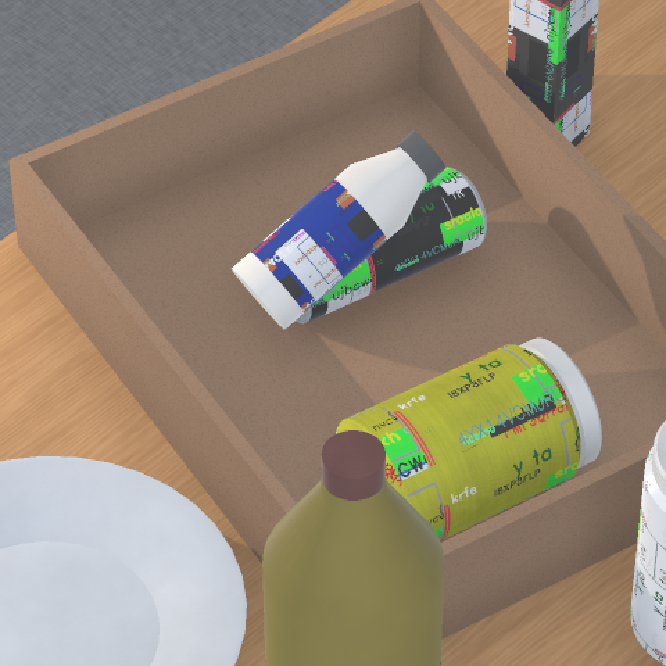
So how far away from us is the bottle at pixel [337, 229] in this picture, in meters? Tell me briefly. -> The bottle at pixel [337, 229] sits about 1.94 m away.
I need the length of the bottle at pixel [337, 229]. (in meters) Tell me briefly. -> About 0.14 m, I think.
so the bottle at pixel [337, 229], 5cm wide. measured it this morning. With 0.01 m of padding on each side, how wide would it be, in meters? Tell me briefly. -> That comes to 0.07 m.
